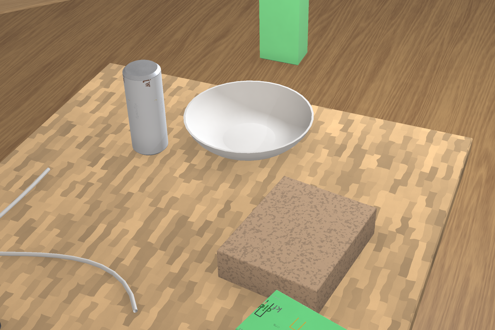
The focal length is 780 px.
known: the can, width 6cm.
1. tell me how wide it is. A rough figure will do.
6cm.
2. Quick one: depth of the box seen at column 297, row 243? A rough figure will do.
Around 107cm.
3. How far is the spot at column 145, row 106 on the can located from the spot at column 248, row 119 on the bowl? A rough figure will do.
Around 21cm.
